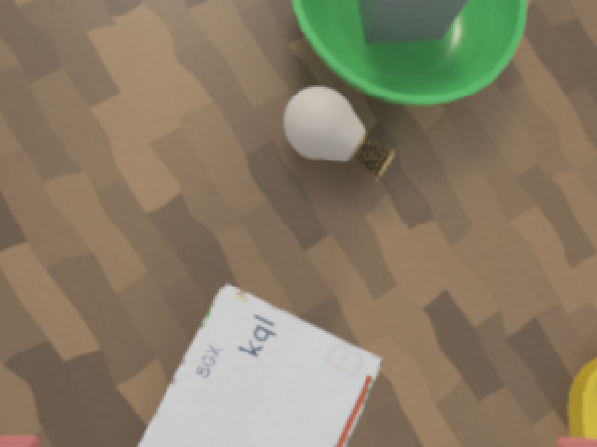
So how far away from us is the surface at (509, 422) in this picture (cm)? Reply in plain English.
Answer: Its depth is about 26 centimeters.
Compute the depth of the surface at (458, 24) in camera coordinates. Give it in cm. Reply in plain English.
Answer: 29 centimeters or so.
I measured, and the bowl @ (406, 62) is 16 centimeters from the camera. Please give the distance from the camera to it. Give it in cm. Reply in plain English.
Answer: The stated value is 16 centimeters.
